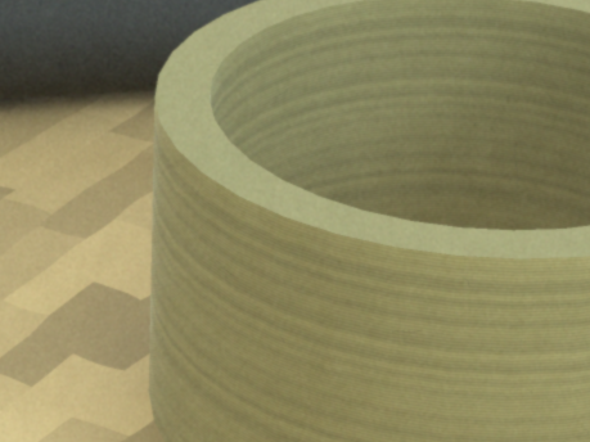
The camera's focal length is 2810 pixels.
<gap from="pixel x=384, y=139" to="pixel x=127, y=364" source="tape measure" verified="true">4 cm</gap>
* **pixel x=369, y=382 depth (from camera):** 27 cm.
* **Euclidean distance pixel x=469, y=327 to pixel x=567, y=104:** 6 cm.
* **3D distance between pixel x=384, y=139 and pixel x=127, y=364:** 4 cm.
